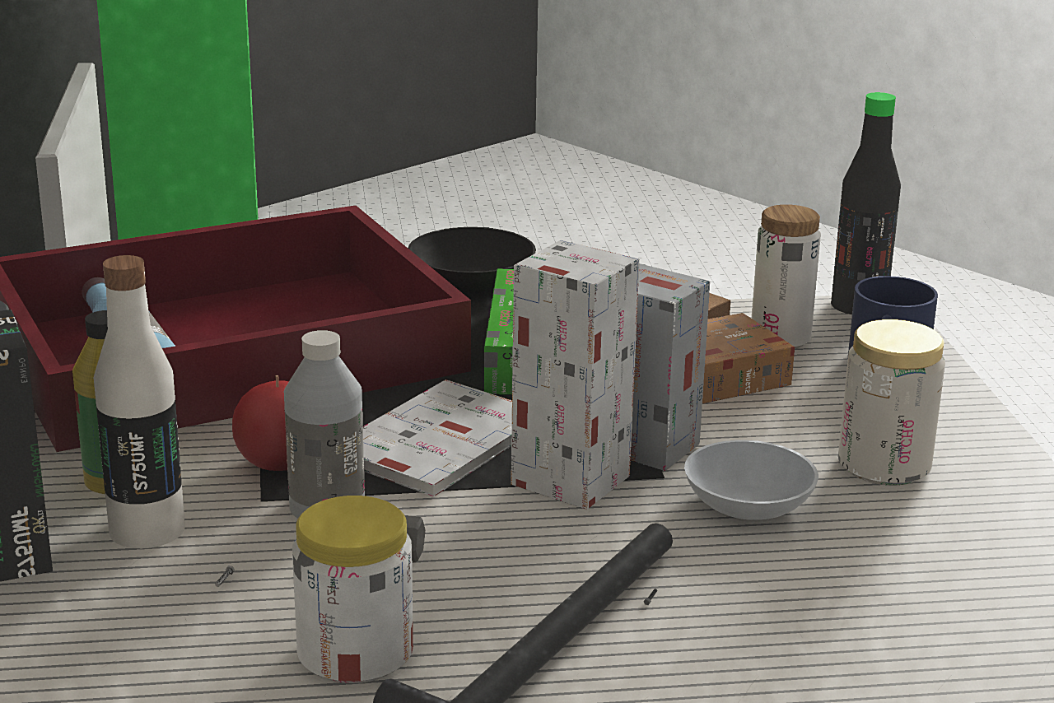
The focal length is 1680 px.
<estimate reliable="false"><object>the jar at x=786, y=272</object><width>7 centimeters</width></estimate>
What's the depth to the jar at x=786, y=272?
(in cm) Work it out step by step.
True size ~ 6.0 cm
Edge pixels: (755, 273), (816, 278)
Size in pixels = sqrt((816 - 755)**2 + (278 - 273)**2) = 61 px
Distance from the camera = focal length * true size / size in pixels = 1680 * 6.0 / 61 = 165.2 cm
